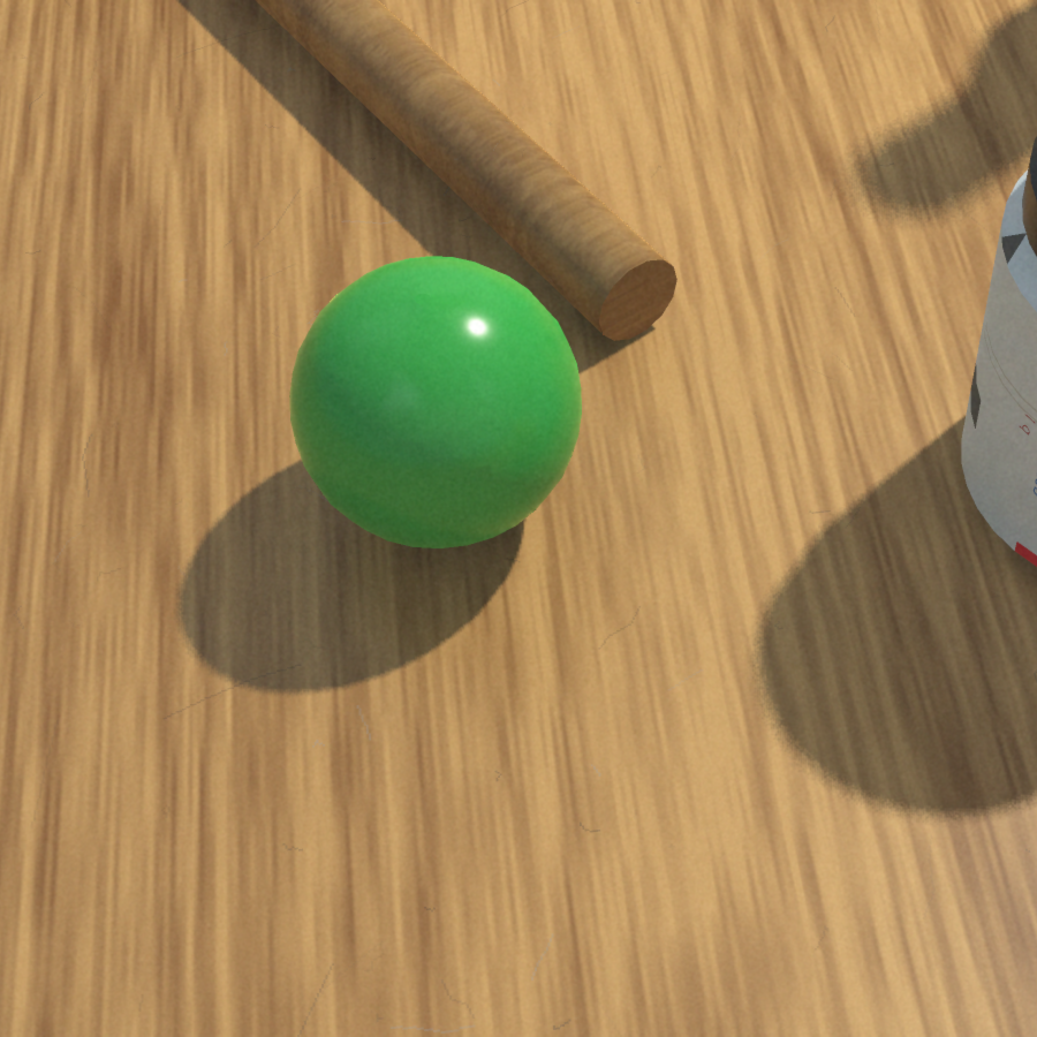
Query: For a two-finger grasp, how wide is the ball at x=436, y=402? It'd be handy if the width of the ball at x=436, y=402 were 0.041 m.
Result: 0.064 m
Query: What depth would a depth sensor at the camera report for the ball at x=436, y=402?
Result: 0.409 m
